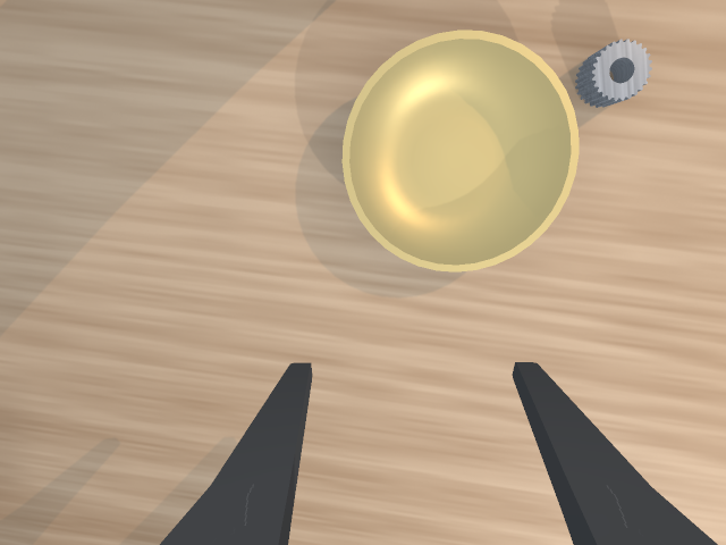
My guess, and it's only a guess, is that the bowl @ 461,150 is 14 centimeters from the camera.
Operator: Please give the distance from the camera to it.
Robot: 18.6 centimeters
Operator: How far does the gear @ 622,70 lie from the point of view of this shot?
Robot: 17.2 centimeters
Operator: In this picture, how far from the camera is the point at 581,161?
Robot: 18.7 centimeters
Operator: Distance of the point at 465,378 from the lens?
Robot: 21.3 centimeters
